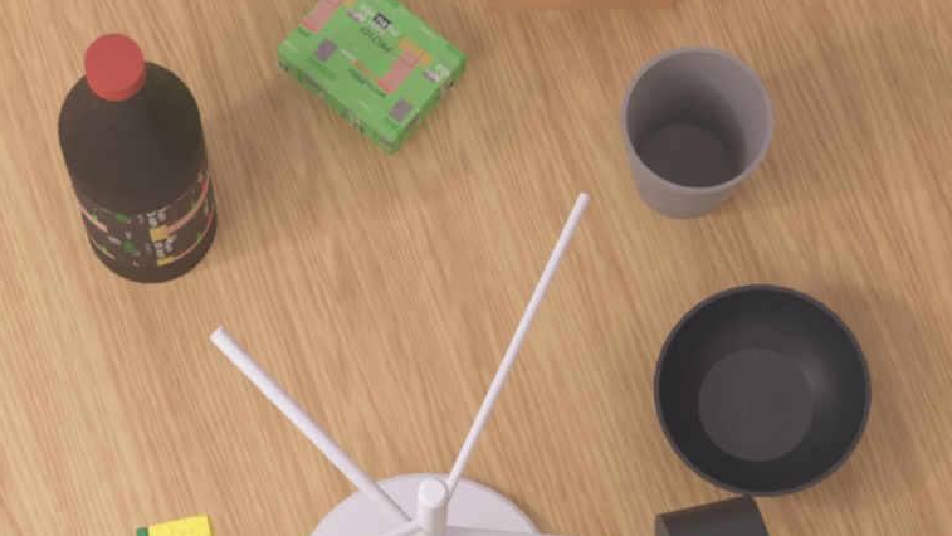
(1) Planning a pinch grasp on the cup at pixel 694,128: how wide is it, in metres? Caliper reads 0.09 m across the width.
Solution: 0.09 m
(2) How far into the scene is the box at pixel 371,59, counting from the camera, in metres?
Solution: approximately 2.15 m
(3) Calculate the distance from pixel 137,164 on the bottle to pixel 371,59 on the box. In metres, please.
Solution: approximately 0.25 m
